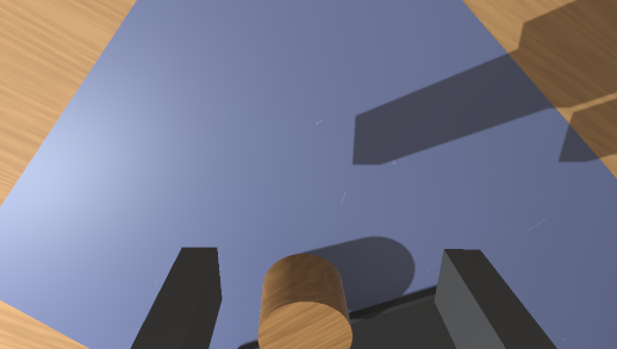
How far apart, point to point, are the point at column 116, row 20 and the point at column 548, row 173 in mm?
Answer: 206
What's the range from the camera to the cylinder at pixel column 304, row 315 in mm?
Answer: 165
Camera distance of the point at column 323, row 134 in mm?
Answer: 169
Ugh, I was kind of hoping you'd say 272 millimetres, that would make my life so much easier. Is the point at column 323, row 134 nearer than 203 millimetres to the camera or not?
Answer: yes
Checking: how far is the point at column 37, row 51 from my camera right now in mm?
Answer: 148
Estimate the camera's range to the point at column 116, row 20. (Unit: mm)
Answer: 146
